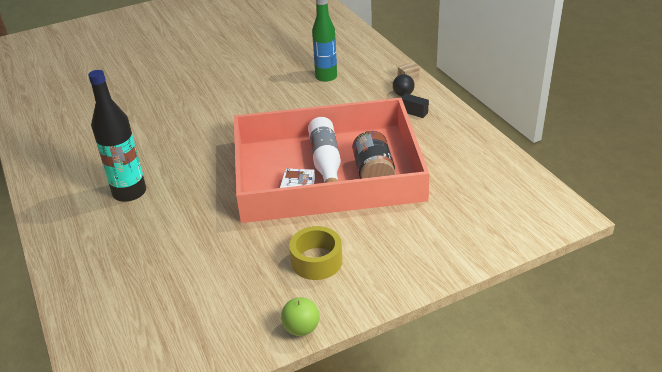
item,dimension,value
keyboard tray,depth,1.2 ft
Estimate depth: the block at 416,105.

5.9 ft.

